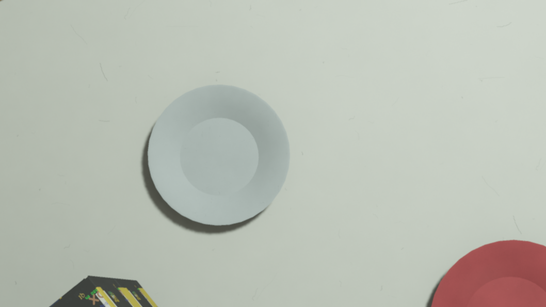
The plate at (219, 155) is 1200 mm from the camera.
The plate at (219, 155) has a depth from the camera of 1200 mm.
